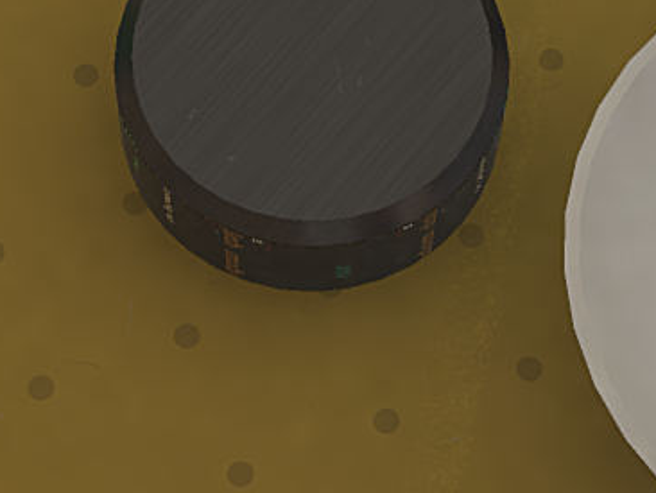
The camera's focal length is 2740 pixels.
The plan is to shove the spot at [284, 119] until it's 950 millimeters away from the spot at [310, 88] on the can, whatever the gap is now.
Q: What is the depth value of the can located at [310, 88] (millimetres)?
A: 582
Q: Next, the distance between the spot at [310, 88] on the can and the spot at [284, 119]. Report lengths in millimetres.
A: 9
